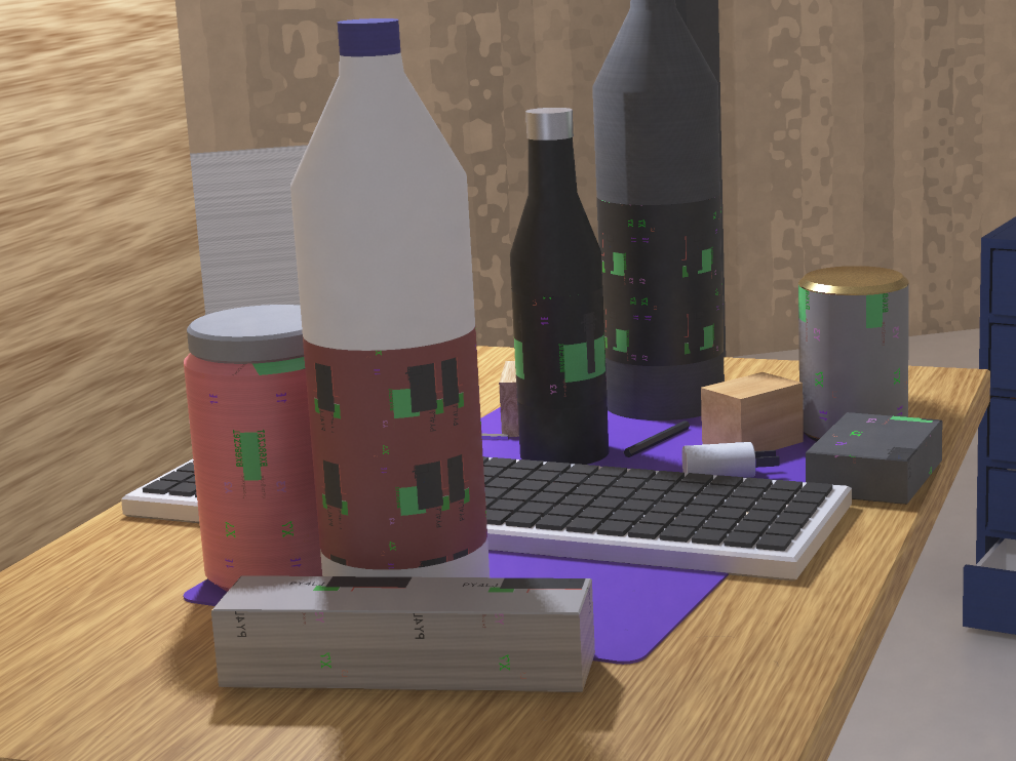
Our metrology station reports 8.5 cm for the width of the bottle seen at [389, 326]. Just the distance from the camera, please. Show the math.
Physical size ≈ 8.5 cm (from the question)
Endpoints: (300, 305), (472, 295)
Apparent size = √((472 − 300)² + (305 − 295)²) = 172 px
Focal length ≈ 1880 px
Depth = focal length × physical size ÷ apparent size = 1880 × 8.5 ÷ 172 = 92.9 cm
